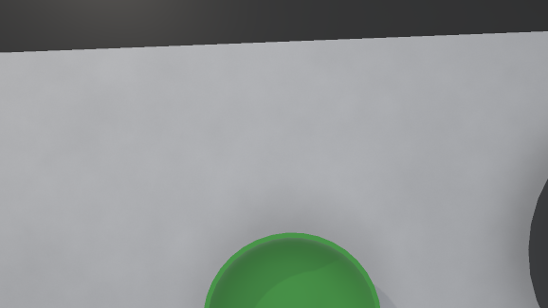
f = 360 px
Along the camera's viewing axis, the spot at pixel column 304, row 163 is 252 millimeters out.
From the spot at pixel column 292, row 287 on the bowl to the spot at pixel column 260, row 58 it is 160 millimeters.
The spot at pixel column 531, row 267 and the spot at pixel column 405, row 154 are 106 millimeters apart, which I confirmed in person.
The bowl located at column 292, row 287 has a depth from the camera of 249 millimeters.
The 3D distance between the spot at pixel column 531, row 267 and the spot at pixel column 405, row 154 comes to 106 millimeters.
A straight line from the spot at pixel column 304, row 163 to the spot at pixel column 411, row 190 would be 77 millimeters long.
